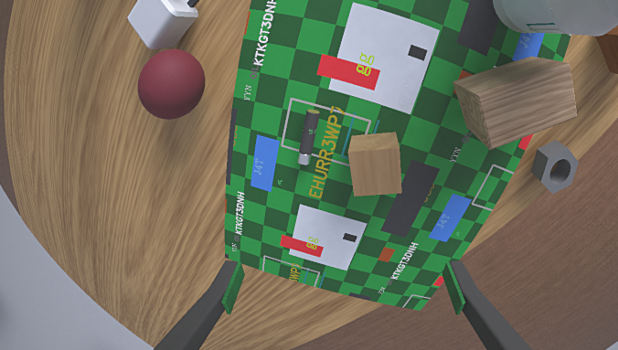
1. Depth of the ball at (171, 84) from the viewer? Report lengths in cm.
approximately 17 cm
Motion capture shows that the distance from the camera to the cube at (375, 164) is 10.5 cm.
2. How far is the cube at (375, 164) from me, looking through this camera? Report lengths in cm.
10.5 cm
